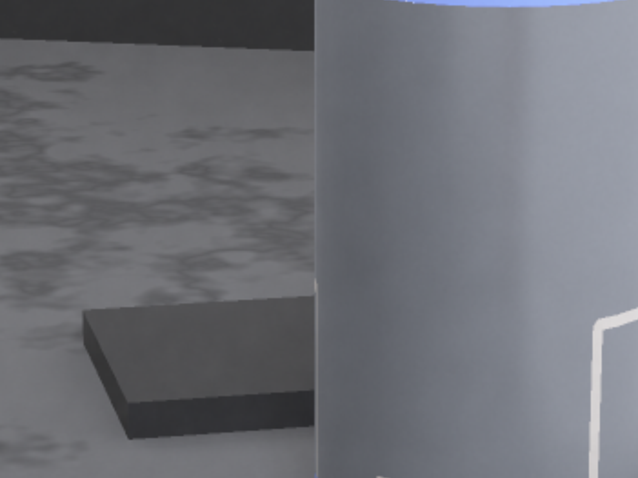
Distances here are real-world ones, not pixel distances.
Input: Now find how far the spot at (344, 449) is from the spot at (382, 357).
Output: 1.8 centimeters
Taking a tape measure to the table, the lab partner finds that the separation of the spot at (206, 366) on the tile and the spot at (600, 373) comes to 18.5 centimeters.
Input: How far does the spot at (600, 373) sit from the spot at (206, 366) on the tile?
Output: 18.5 centimeters
